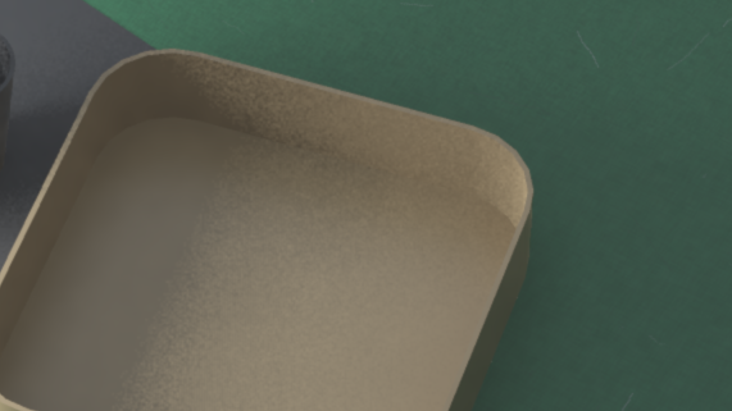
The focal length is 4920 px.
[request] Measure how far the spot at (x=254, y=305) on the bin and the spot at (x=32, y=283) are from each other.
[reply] approx 0.15 metres
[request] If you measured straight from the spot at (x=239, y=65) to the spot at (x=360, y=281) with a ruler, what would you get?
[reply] Somewhere around 0.17 metres.
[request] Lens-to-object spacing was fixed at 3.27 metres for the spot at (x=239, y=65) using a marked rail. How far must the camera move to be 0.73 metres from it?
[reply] That would be 2.54 metres.
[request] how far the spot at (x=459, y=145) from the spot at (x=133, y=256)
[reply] It comes to 0.23 metres.
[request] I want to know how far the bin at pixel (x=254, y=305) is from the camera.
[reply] It's 3.23 metres away.
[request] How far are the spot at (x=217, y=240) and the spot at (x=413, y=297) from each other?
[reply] Straight line: 0.14 metres.
